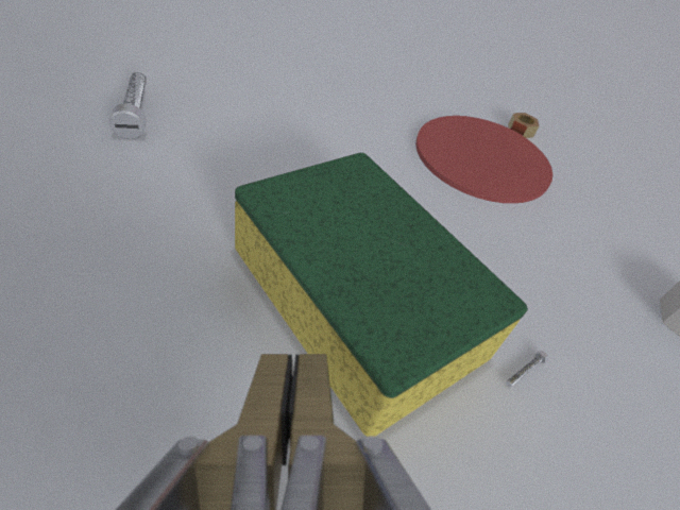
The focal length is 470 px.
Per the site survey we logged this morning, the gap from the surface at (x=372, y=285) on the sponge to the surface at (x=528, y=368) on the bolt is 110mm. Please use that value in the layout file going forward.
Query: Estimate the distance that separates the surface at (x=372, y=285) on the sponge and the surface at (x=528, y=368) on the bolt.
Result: 110mm
